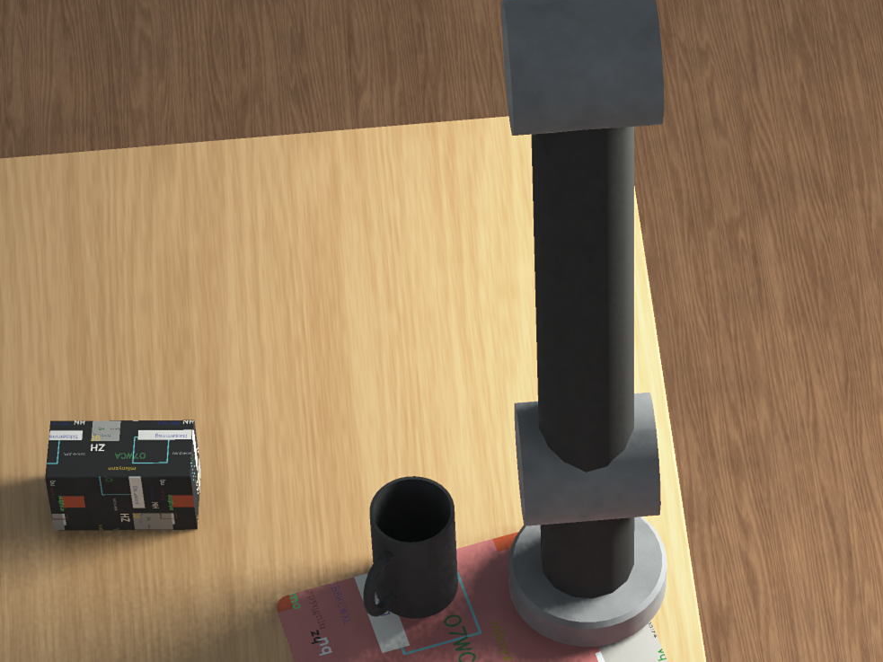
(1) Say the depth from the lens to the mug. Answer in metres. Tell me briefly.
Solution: The depth of the mug is 3.6 meters.
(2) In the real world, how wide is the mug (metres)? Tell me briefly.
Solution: The true width of the mug is 0.07 meters.
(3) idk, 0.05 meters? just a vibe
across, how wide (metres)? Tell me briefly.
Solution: For the mug, the width is 0.07 meters.
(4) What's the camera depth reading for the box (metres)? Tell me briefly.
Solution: Measured from the camera, the box is 3.68 meters away.
